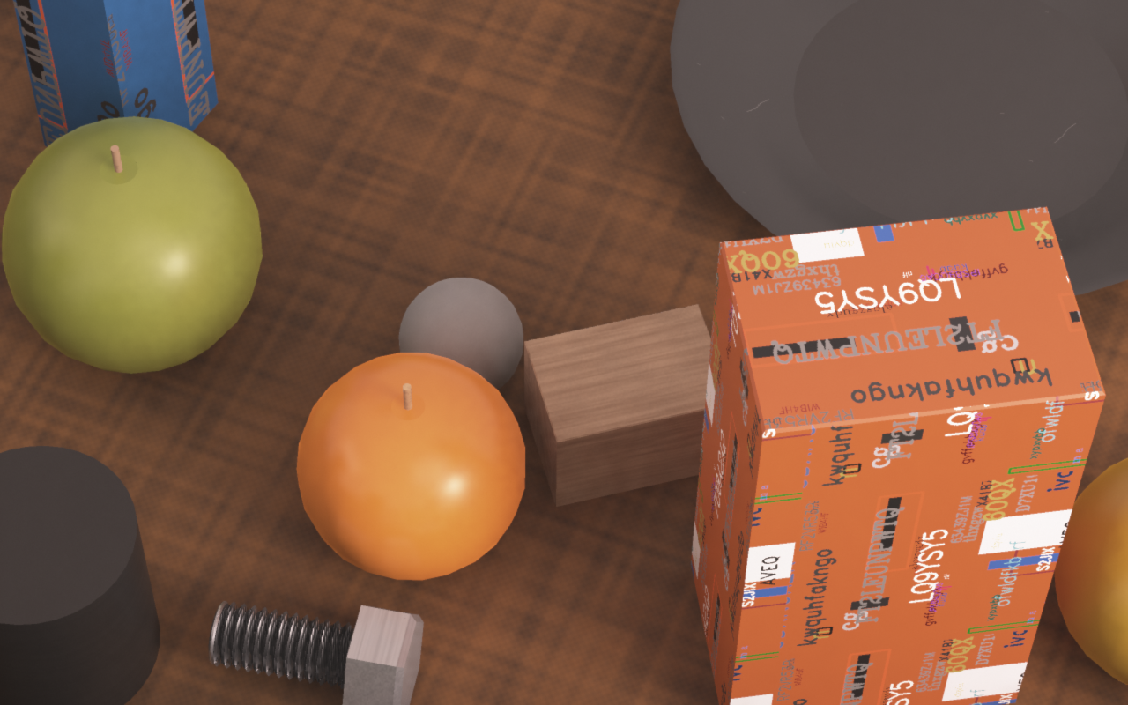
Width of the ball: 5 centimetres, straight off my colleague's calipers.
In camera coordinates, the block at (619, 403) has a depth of 113 centimetres.
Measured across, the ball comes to 5 centimetres.
